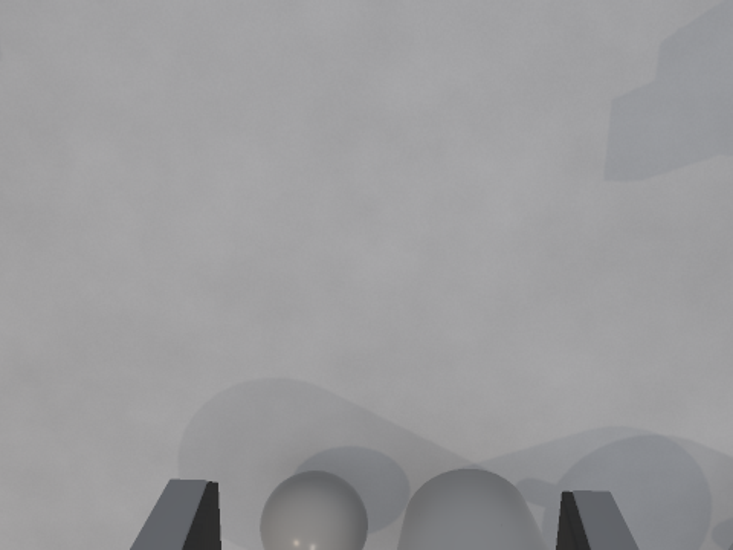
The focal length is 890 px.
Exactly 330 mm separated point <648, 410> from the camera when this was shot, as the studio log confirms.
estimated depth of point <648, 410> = 330 mm.
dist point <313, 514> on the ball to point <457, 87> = 154 mm.
